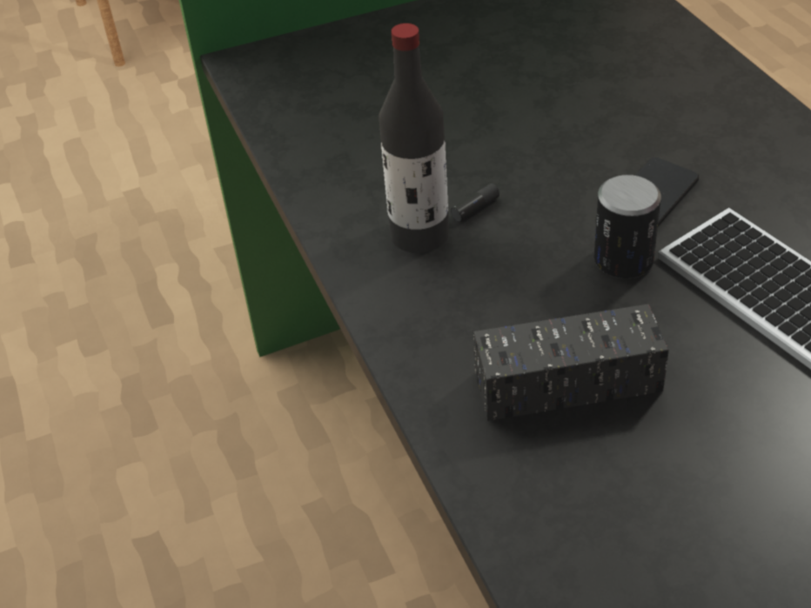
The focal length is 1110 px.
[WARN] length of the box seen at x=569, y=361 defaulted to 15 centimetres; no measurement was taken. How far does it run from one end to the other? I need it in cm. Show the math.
Distance from the camera ≈ 118.4 cm
Edges: (476, 376), (665, 345)
Apparent span = √((665 - 476)² + (376 - 345)²) = 192 px
True span = distance from the camera · apparent span / focal length = 118.4 · 192 / 1110 = 20.5 cm
